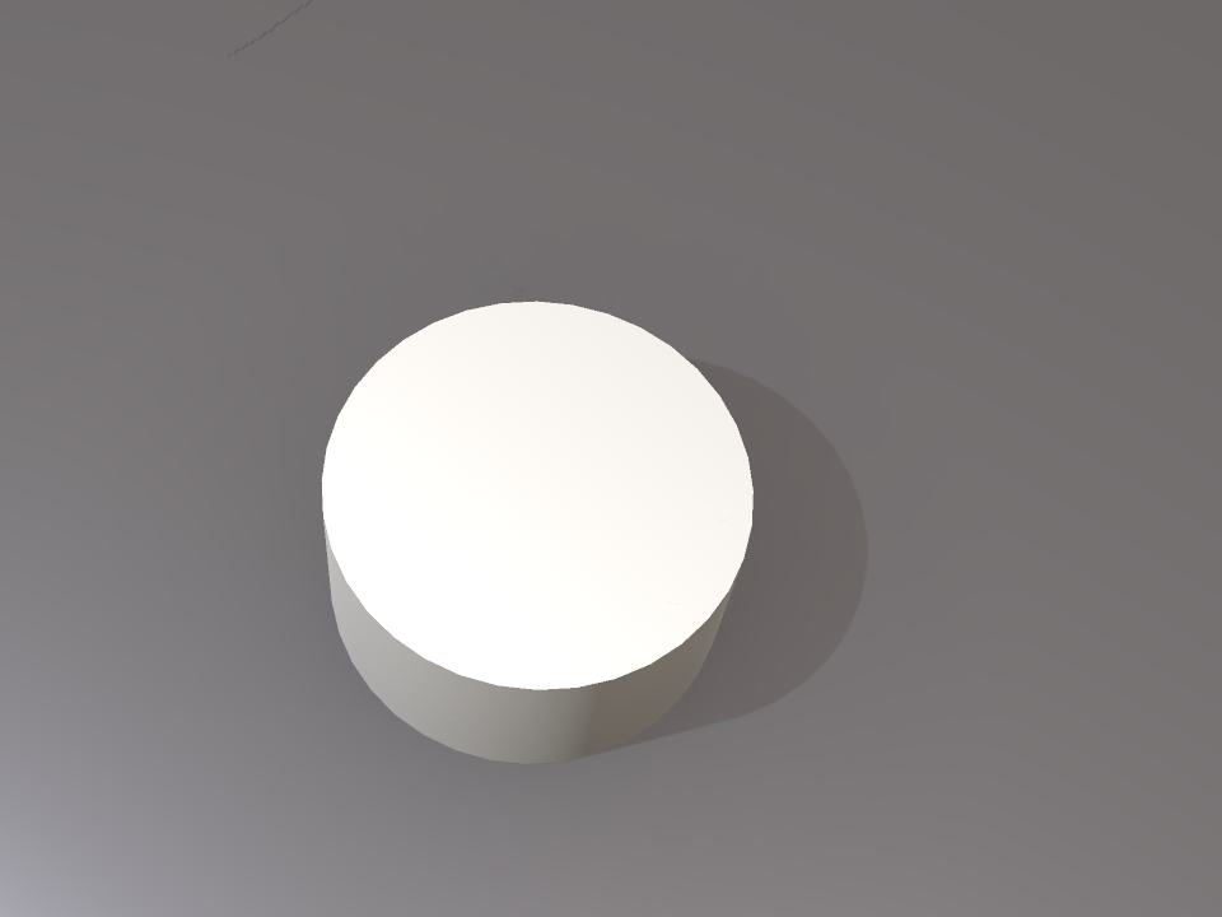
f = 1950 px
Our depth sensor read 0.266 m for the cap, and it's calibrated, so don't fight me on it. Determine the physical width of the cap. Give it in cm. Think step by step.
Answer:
Depth = 26.6 cm (your figure)
Endpoints: (325, 533), (749, 533)
Size in pixels = 749 - 325 = 424 px
True size = depth * size in pixels / focal length = 26.6 * 424 / 1950 = 5.8 cm
